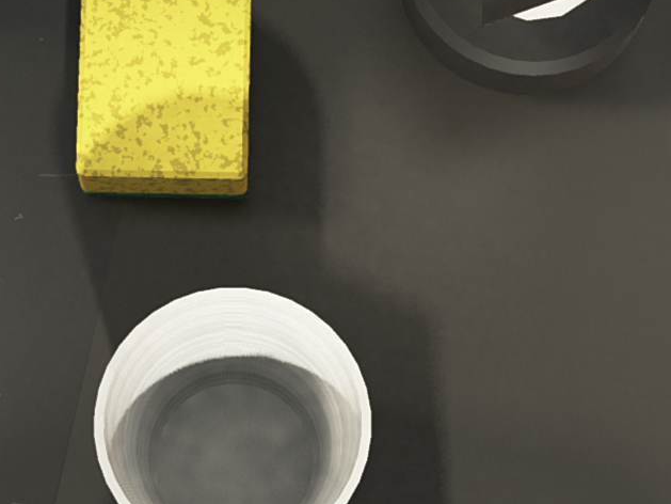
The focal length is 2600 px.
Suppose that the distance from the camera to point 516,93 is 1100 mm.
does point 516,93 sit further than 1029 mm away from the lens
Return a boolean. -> True
